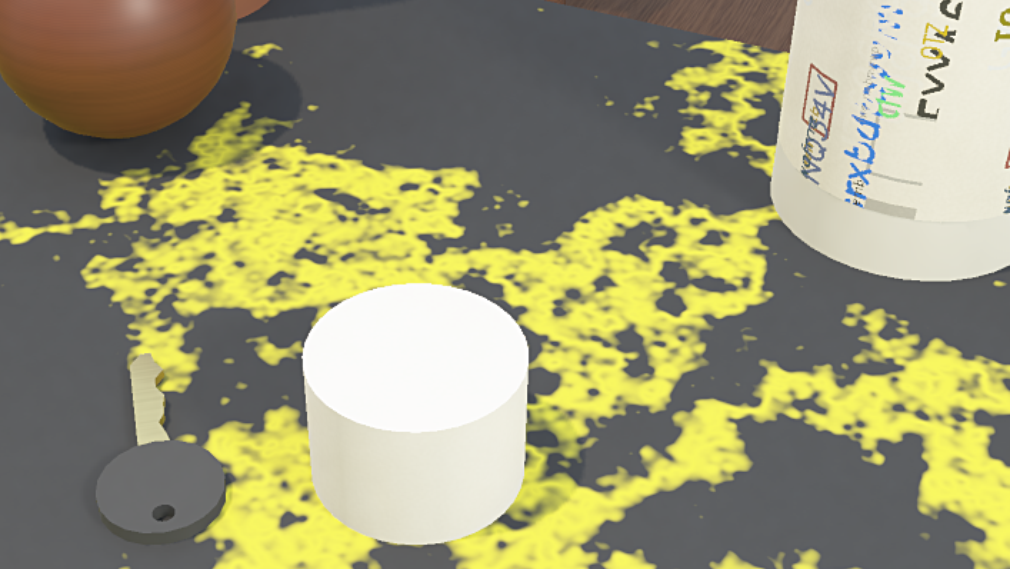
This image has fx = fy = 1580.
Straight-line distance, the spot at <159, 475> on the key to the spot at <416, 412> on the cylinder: 2.1 inches.
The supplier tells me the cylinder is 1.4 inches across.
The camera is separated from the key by 10.8 inches.
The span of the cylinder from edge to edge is 1.4 inches.
